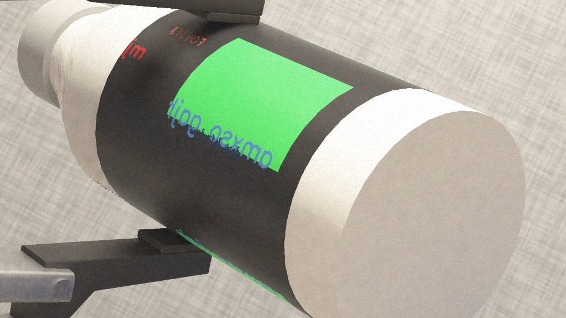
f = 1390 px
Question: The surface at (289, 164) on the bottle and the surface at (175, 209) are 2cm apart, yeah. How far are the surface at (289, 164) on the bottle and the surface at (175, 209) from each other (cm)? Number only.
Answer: 2

